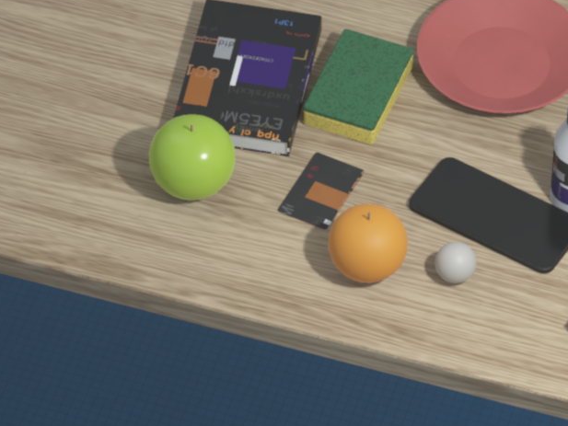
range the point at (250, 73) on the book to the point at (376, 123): 0.5 ft.
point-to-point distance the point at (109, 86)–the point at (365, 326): 1.3 ft.
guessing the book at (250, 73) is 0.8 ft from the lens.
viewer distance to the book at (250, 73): 16.1 ft.
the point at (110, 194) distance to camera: 15.9 ft.
